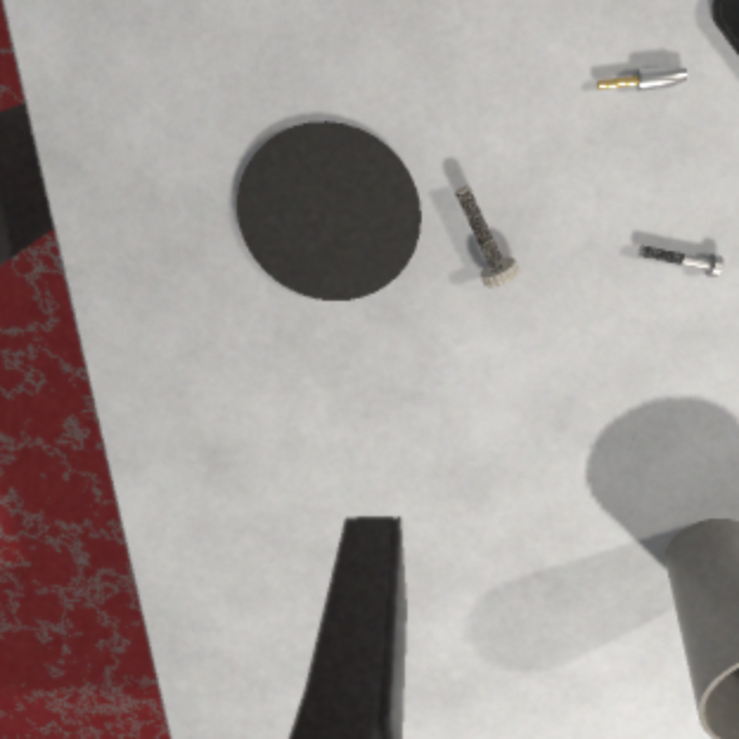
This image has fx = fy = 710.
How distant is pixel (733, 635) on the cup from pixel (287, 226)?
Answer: 304 millimetres
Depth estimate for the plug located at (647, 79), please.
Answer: 290 millimetres
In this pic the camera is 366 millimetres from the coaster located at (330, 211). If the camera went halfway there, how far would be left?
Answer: 183 millimetres
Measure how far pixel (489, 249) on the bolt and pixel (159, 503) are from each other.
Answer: 275 millimetres
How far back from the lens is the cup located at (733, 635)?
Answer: 370 millimetres
